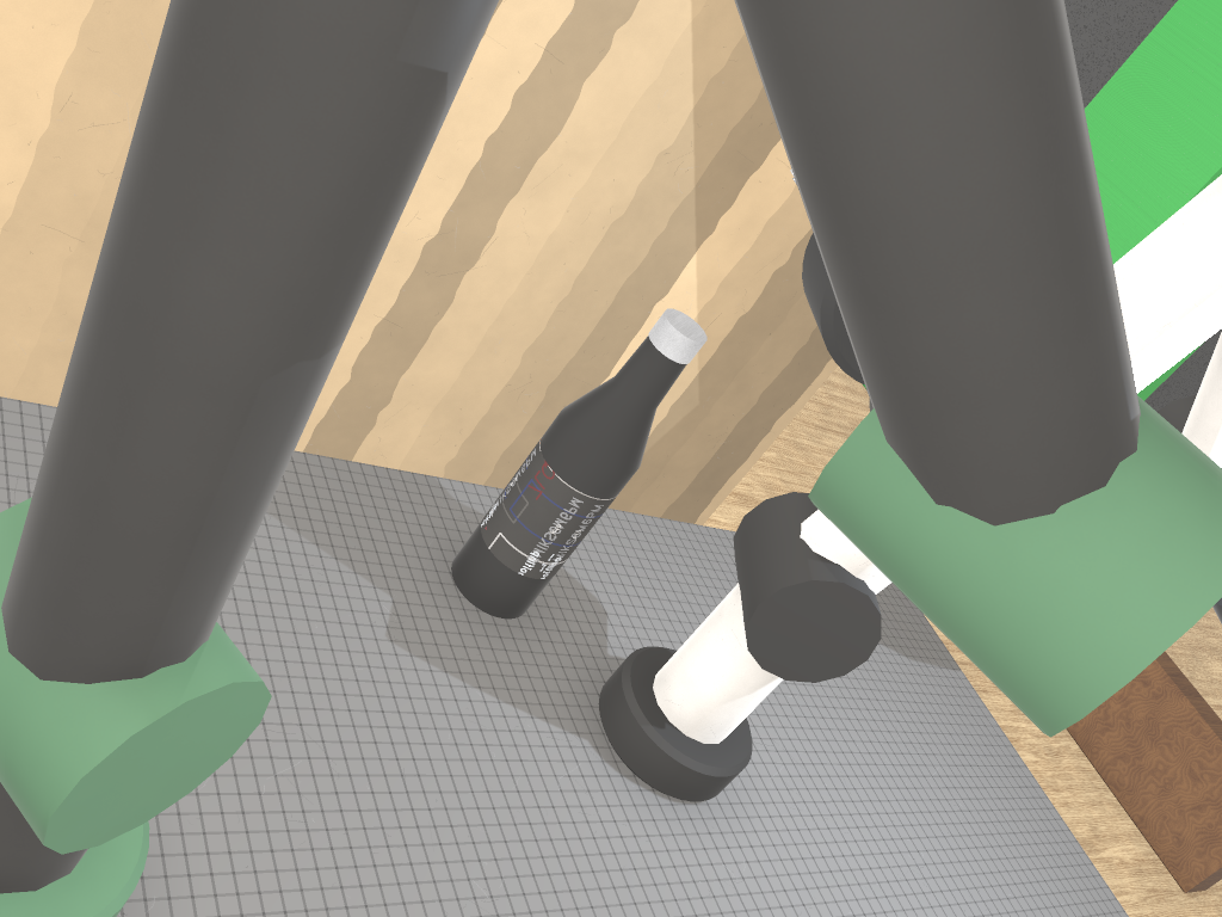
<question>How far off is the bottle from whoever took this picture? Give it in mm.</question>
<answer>Around 738 mm.</answer>
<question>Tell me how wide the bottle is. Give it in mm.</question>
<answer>Around 58 mm.</answer>
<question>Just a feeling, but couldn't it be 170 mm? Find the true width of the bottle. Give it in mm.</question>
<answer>Around 58 mm.</answer>
